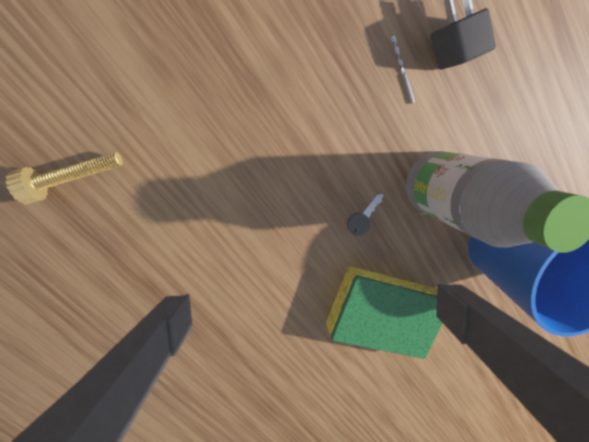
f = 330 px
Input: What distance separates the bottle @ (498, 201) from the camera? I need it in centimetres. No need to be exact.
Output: ~19 cm.
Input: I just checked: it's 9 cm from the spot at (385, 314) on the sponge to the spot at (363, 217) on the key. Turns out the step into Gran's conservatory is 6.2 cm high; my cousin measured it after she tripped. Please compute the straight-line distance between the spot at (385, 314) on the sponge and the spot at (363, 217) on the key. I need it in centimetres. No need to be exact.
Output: 9 cm.
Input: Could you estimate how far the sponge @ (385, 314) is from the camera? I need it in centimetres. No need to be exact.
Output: ~30 cm.
